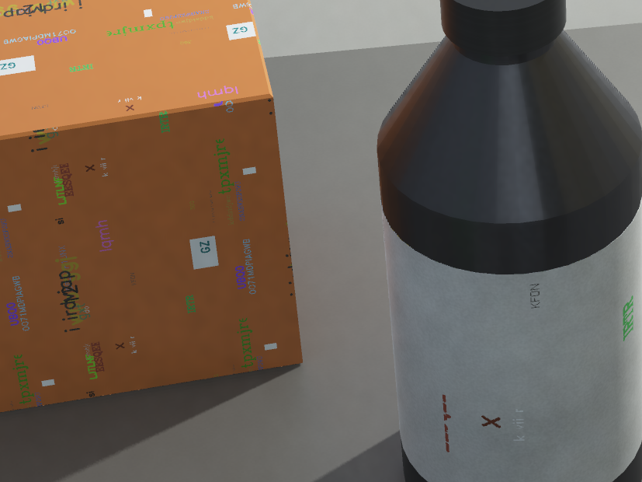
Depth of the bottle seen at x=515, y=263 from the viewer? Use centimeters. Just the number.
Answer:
66.9
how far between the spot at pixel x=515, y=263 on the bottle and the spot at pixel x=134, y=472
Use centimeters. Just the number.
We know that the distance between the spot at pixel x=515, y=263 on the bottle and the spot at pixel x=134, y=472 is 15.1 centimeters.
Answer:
15.1
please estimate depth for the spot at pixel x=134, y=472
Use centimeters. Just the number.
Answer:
76.7
